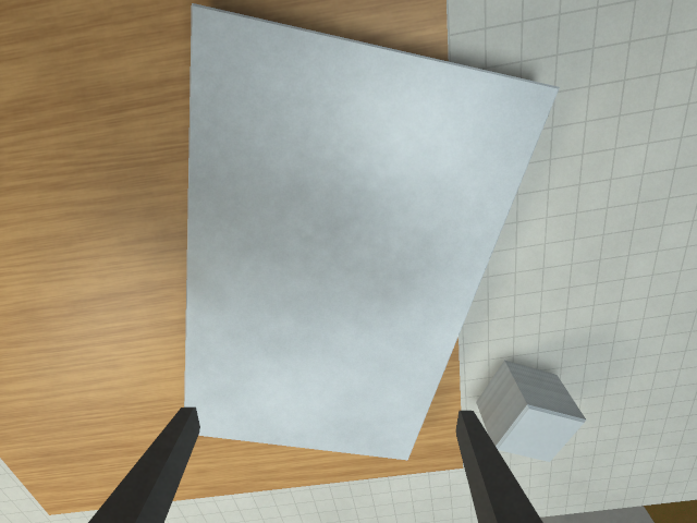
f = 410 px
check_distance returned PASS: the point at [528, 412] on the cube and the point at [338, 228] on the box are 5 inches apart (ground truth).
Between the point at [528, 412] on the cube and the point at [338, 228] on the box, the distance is 5 inches.
